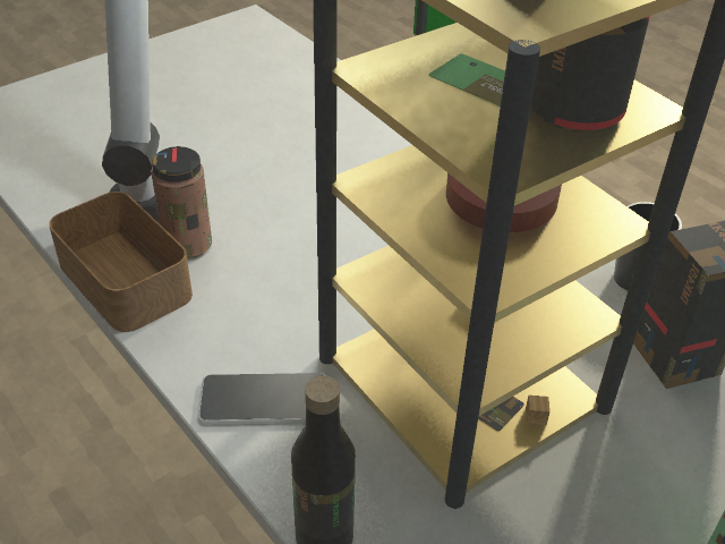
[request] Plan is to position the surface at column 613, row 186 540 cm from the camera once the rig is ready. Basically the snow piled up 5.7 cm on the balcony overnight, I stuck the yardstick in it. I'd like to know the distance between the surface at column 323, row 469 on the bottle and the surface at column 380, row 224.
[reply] 23.9 cm
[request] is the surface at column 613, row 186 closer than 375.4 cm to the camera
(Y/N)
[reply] Y
